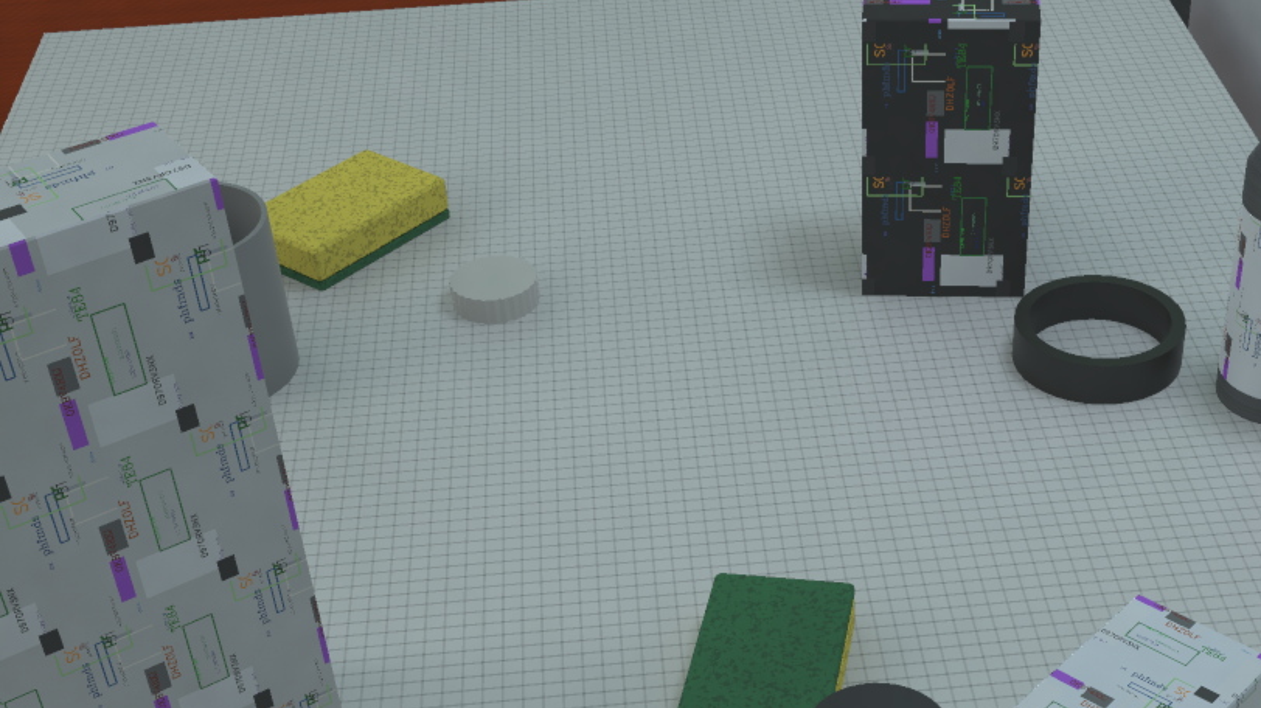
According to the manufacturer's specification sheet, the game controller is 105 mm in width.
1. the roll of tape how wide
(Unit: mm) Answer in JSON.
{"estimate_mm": 88}
